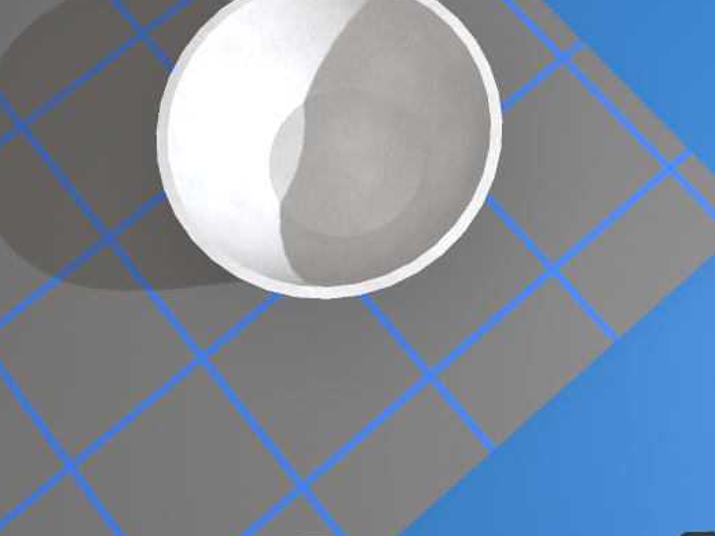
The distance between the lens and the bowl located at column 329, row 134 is 21.9 cm.
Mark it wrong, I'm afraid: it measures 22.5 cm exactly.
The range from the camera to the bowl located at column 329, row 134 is 22.5 cm.
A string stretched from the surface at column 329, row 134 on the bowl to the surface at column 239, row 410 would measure 8.9 cm.
